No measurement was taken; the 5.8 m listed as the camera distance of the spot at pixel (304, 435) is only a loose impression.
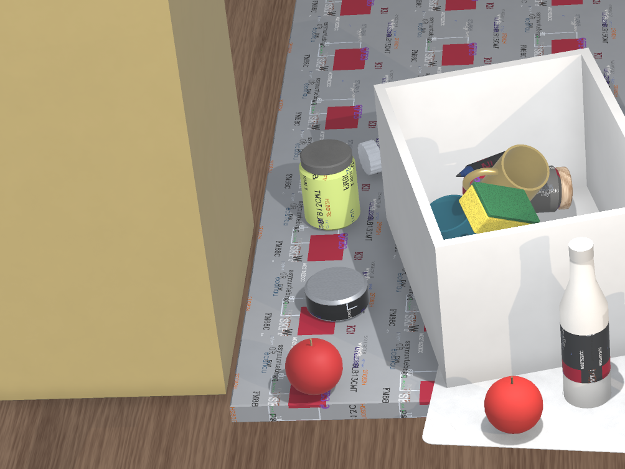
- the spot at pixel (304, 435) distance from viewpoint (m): 4.49
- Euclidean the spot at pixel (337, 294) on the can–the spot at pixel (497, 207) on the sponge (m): 0.29
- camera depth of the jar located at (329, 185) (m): 3.51
